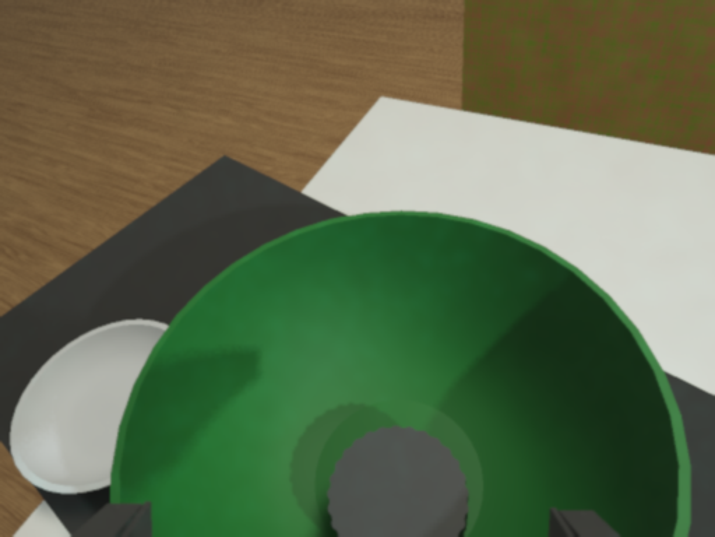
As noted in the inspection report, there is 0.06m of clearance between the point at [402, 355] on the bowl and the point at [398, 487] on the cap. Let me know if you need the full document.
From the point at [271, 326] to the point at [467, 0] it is 0.415m.
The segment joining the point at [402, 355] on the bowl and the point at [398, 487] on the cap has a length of 0.06m.
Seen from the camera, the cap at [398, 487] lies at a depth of 0.171m.
